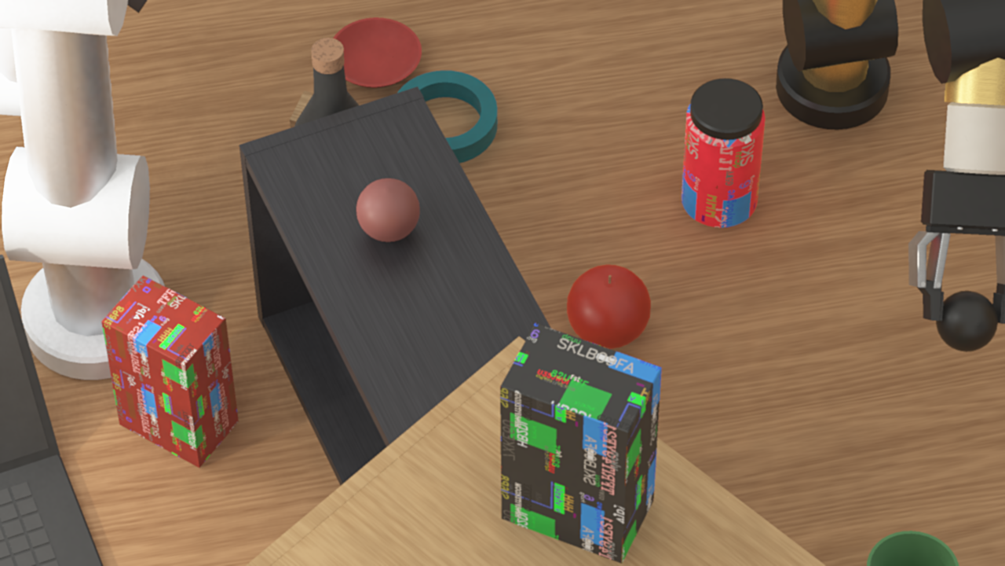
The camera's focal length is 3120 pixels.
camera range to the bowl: 3.29 meters
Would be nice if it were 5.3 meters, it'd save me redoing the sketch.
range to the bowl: 3.29 meters
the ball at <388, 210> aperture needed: 0.06 meters
